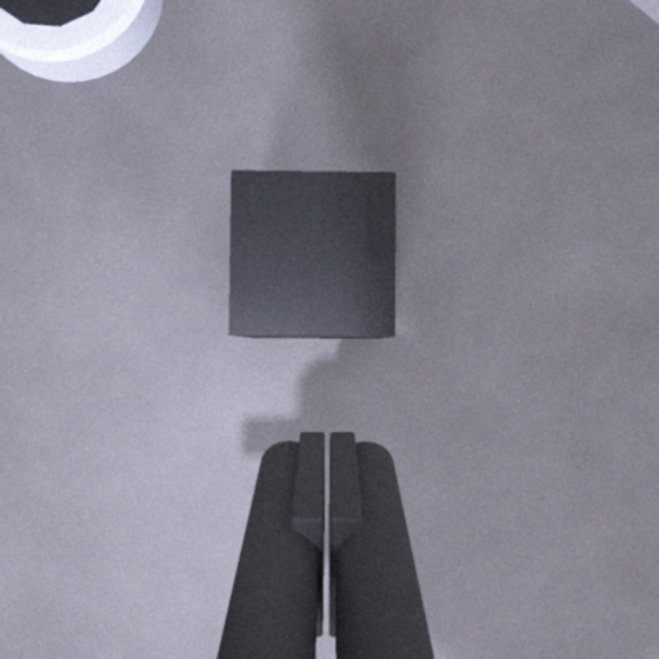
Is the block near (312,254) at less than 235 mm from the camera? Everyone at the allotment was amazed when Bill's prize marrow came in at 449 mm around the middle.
yes
